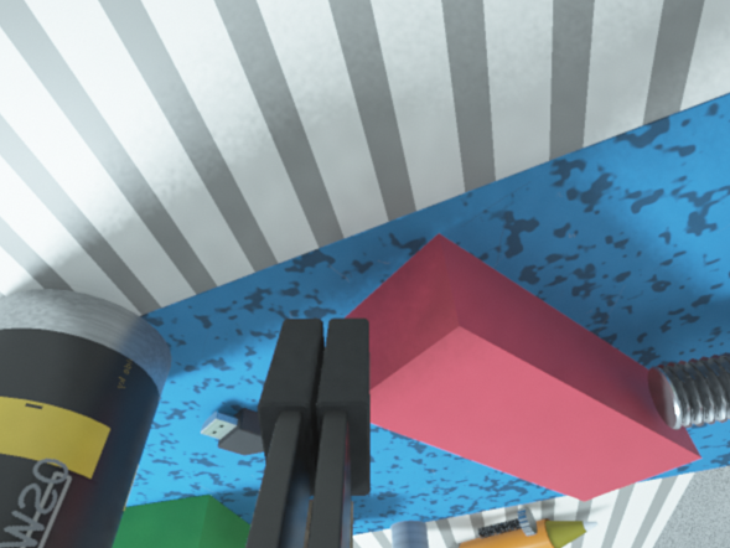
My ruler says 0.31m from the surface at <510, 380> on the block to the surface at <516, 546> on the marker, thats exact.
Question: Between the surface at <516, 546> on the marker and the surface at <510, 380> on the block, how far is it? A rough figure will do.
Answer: 0.31m.

